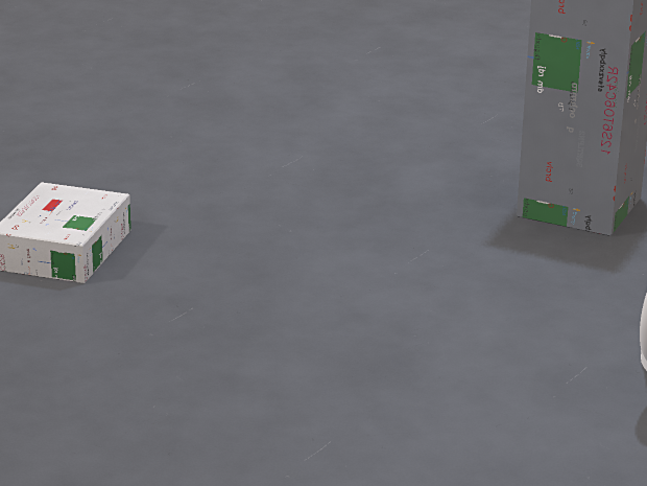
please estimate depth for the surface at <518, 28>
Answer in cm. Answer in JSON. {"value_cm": 165}
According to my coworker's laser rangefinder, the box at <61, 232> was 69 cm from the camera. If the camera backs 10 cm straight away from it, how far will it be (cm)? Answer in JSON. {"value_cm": 79}
